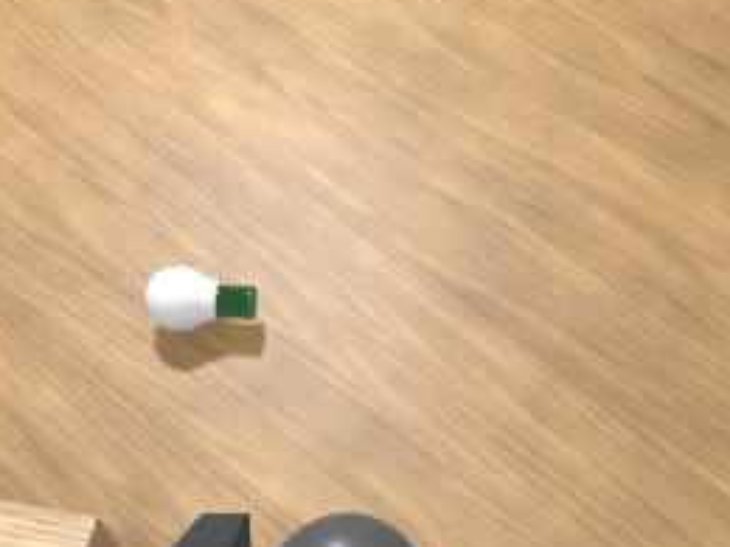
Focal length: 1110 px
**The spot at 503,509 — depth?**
19.1 inches

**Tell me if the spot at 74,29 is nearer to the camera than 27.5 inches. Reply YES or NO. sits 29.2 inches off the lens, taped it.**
NO

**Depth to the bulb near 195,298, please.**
22.9 inches

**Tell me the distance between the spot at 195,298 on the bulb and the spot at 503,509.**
7.5 inches

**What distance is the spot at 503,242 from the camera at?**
24.4 inches

